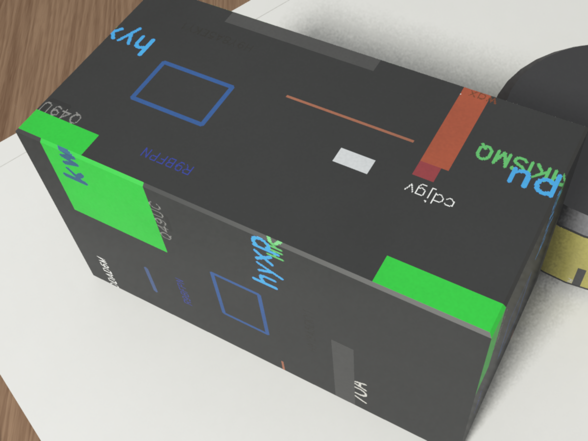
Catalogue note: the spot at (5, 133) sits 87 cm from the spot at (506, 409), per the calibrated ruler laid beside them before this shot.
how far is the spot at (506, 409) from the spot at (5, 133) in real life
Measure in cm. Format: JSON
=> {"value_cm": 87}
